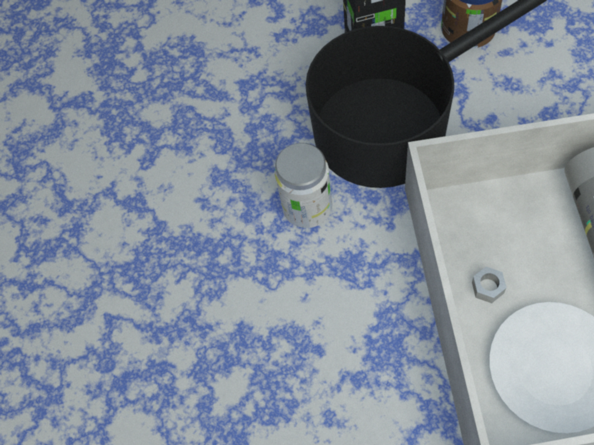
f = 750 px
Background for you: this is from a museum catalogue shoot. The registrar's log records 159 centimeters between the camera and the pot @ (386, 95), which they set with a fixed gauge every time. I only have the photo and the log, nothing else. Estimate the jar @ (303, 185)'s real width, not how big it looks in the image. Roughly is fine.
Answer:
9 centimeters
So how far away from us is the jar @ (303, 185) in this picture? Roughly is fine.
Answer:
That's 131 centimeters.
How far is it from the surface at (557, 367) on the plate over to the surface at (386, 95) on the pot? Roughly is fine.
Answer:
66 centimeters
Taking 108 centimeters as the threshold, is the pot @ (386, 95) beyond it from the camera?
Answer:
yes
